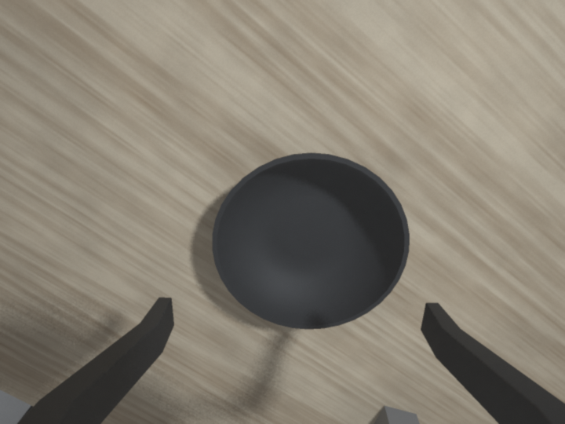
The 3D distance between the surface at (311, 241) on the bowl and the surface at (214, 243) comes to 3 inches.
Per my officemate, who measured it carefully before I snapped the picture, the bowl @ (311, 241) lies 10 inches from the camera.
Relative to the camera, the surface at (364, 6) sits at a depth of 8 inches.
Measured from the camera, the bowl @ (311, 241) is 10 inches away.
